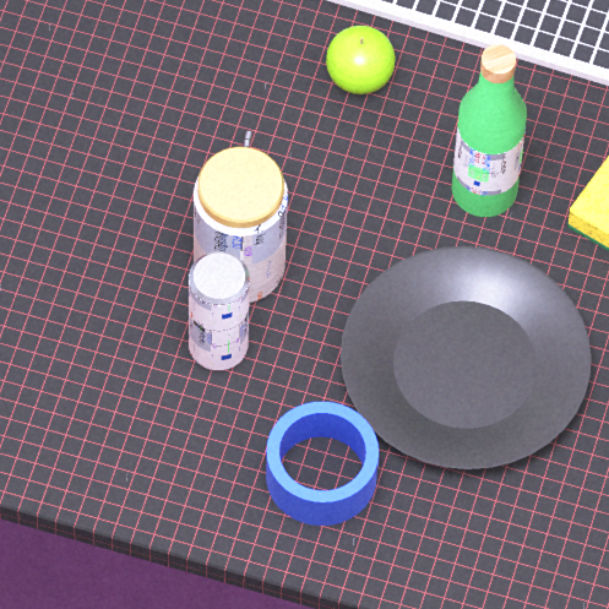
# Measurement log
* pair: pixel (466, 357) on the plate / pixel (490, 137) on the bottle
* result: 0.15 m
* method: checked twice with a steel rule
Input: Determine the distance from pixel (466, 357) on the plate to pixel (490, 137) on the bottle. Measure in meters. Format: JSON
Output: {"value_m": 0.15}
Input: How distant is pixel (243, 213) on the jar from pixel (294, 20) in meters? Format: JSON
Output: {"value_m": 0.25}
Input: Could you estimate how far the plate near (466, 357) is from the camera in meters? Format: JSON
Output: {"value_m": 3.35}
